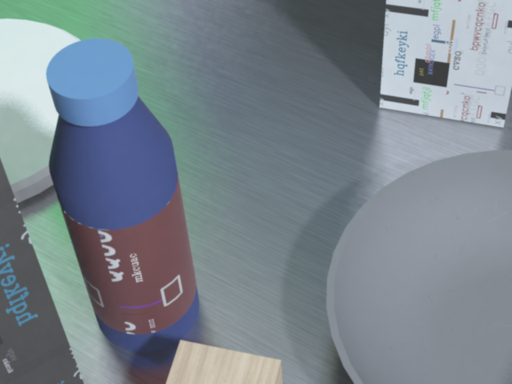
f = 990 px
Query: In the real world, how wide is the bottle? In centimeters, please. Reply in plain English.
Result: 4.5 centimeters wide.
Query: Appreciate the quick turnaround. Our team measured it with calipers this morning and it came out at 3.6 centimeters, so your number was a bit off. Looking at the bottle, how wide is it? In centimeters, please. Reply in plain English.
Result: 3.6 centimeters
